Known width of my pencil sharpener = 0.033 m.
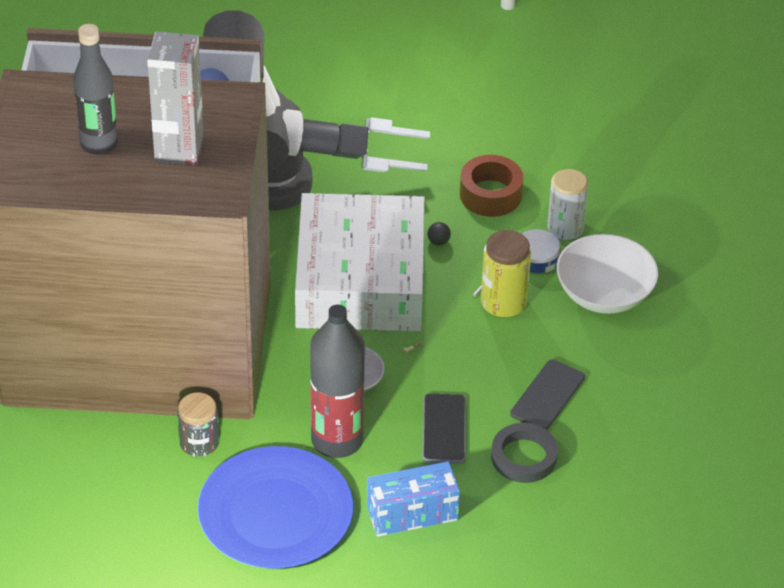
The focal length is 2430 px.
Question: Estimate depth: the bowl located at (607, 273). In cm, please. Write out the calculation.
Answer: Physical size ≈ 17.6 cm
Opposite edges: (557, 274), (657, 274)
Size in the image = 657 - 557 = 100 px
Depth = focal length * physical size / size in the image = 2430 * 17.6 / 100 = 427.7 cm
